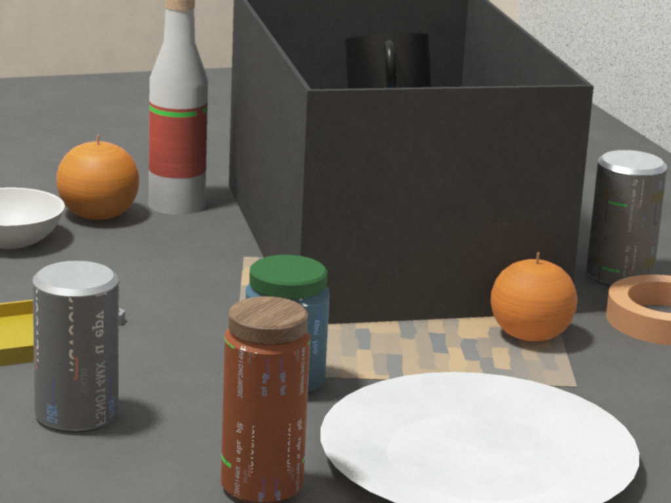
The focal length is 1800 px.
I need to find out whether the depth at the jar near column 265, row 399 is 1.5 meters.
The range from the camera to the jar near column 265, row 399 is 1.28 meters.
